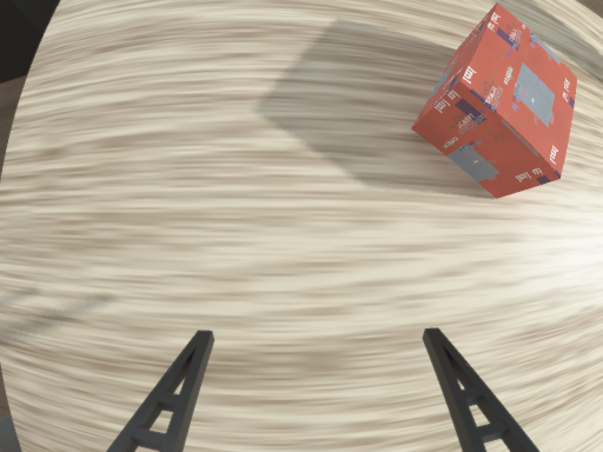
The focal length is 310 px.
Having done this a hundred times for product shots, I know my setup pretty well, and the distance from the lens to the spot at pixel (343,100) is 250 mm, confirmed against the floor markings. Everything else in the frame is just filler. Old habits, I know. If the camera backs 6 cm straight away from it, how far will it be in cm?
31 cm
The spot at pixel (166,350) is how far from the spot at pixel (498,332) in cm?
28.8 cm
